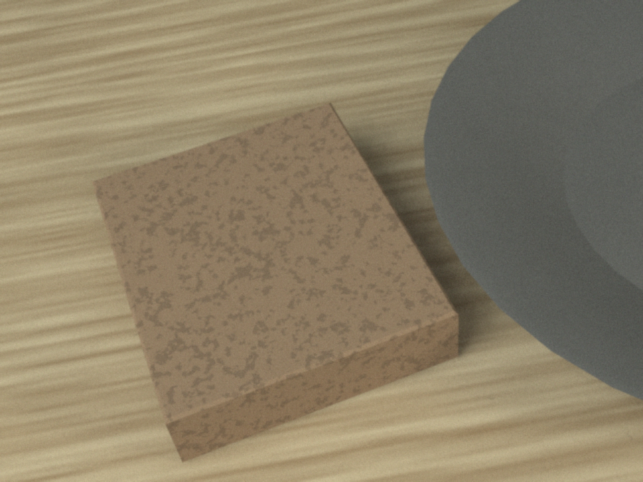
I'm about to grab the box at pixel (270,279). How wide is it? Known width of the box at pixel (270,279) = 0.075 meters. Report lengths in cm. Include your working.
Actual size = 7.5 cm, as given
So the width is 7.5 cm.
